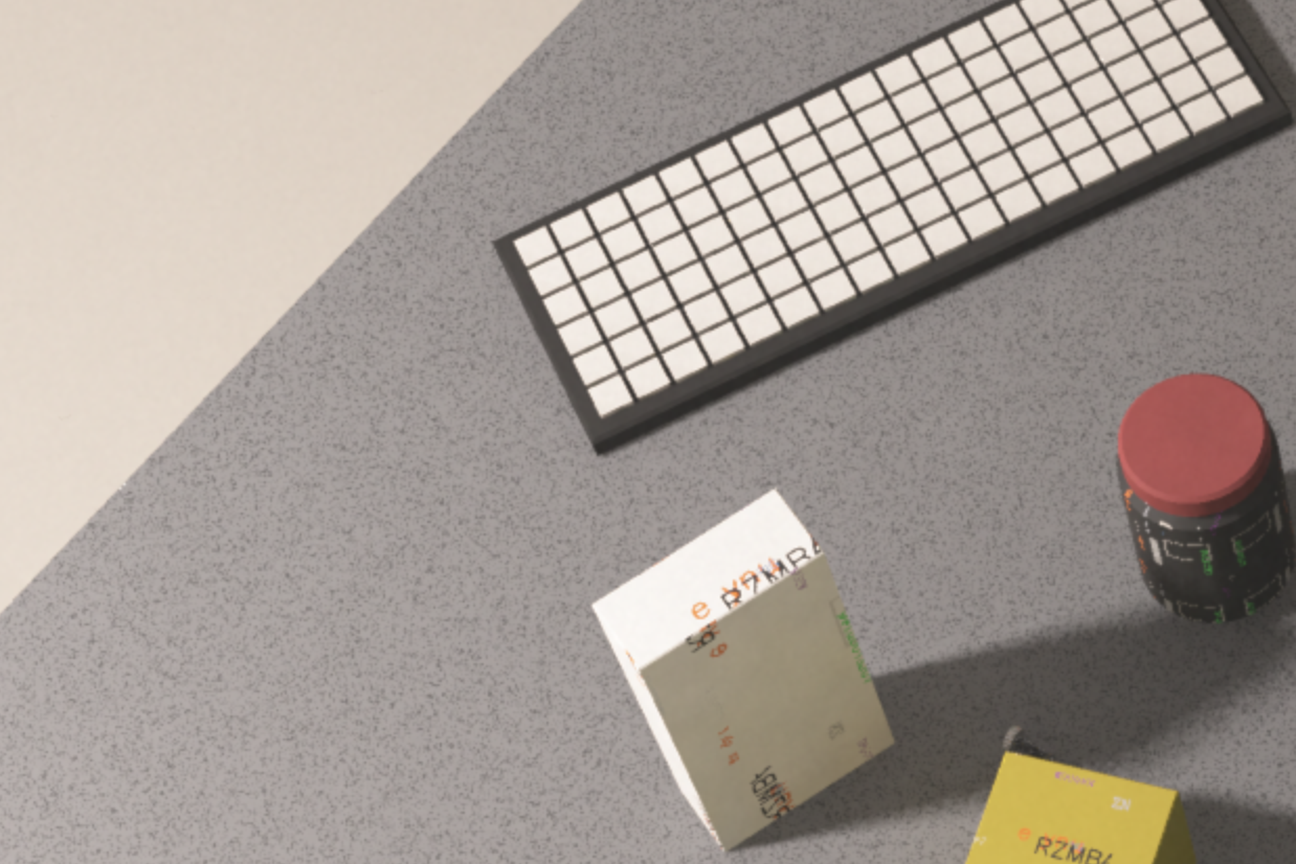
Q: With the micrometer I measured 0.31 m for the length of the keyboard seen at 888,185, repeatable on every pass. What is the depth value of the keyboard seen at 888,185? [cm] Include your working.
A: Physical span ~ 31.0 cm (as stated)
Endpoints: (544, 348), (1232, 20)
Apparent span = sqrt((1232 - 544)**2 + (348 - 20)**2) = 762 px
Focal length ~ 4240 px
Distance = focal length * physical span / apparent span = 4240 * 31.0 / 762 = 172.5 cm
